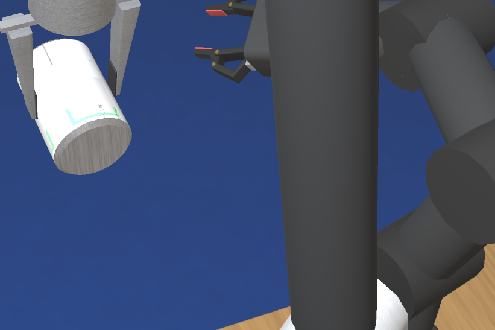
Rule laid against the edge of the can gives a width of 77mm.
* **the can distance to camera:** 943mm
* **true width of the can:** 77mm
